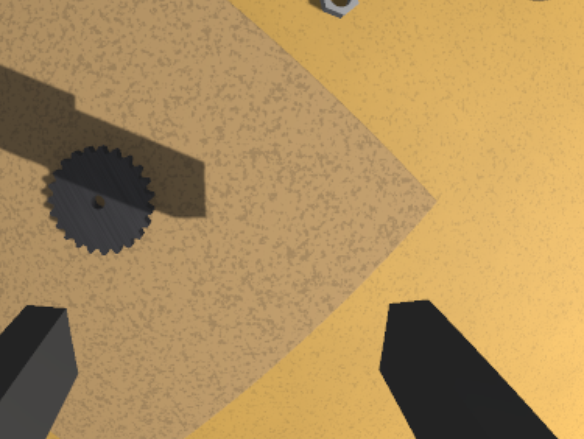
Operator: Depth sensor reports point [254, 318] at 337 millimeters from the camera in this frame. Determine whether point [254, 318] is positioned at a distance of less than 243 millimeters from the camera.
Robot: No
